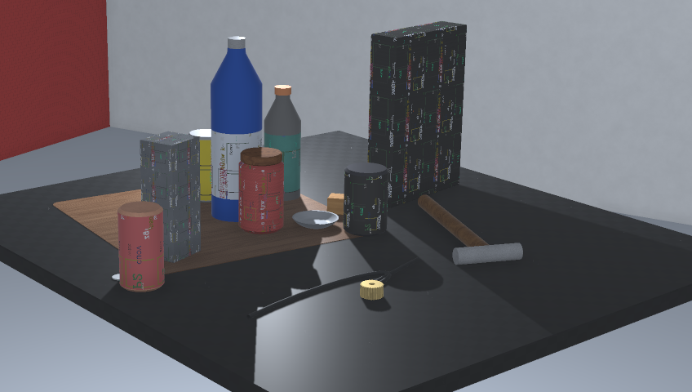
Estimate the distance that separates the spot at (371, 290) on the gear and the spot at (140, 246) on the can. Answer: 0.34 metres
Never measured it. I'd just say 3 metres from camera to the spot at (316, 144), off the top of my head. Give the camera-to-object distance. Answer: 2.81 metres
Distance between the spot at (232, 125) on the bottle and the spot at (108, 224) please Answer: 0.27 metres
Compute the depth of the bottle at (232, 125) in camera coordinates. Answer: 2.23 metres
